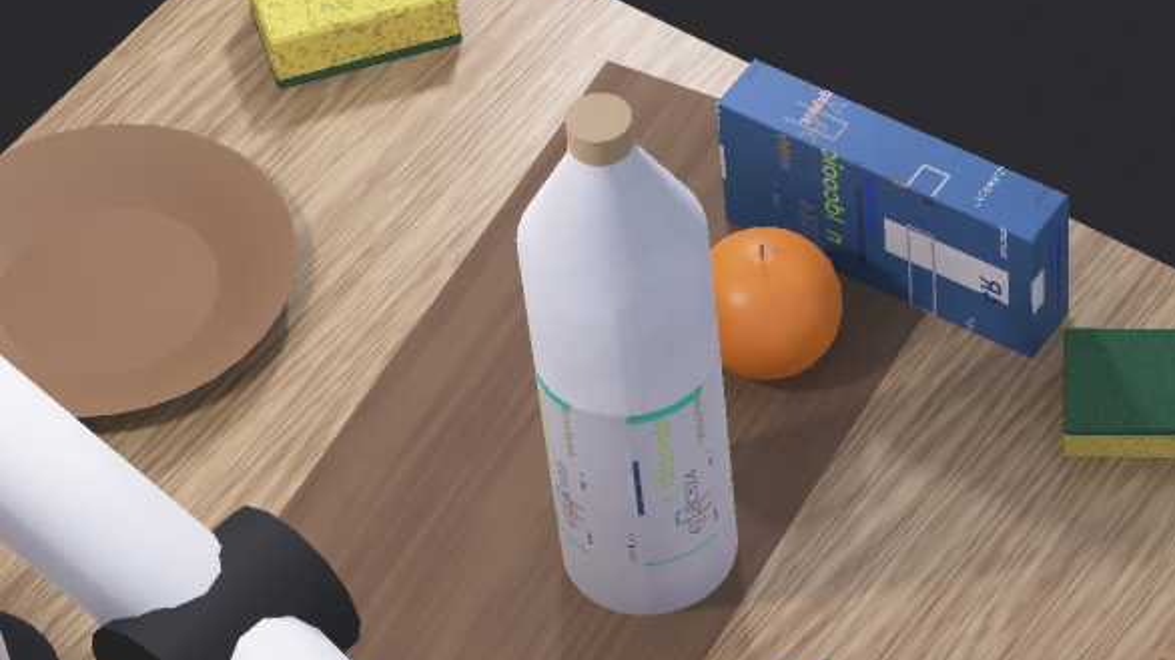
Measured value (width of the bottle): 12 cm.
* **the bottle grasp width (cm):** 12
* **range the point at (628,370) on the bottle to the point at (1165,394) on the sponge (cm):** 45
